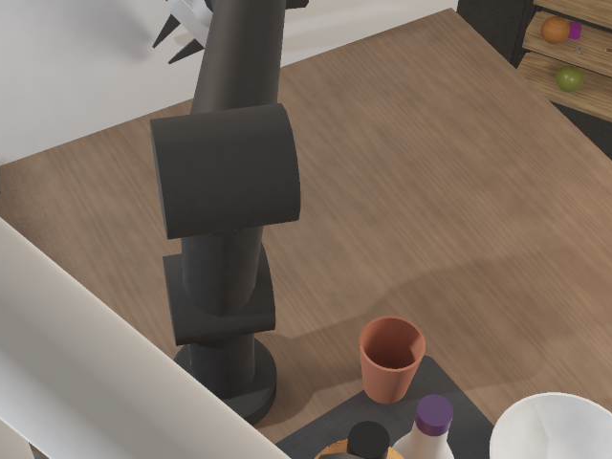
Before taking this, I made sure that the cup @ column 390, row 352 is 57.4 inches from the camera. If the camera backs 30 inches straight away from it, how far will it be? 87.4 inches
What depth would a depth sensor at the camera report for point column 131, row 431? 25.9 inches
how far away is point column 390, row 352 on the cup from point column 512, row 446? 8.4 inches
